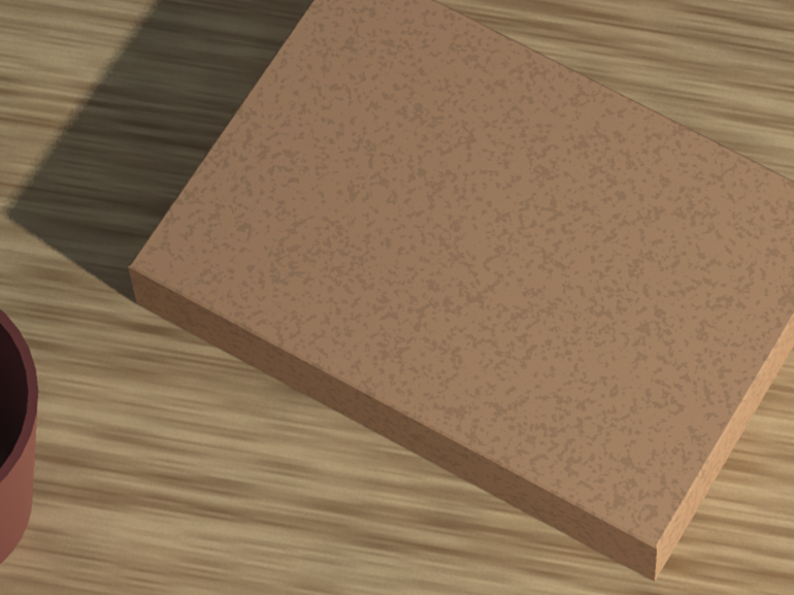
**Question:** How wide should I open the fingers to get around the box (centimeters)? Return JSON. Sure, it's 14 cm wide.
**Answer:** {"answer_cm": 14}

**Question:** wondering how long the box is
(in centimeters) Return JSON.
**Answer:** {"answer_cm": 20.1}

